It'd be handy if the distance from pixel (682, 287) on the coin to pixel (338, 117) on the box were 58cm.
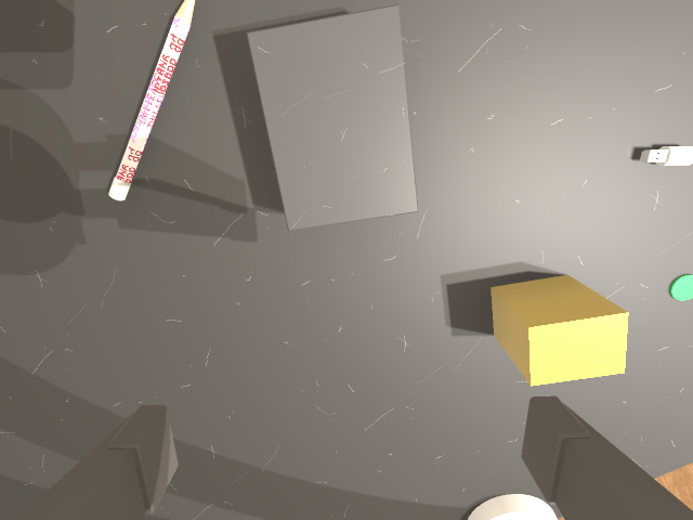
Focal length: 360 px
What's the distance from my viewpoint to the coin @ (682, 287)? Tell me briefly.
Somewhere near 27.5cm.
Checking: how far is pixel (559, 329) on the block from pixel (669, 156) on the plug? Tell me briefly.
I'd say 13.9cm.
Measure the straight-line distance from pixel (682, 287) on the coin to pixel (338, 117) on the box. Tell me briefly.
Roughly 29cm in a straight line.
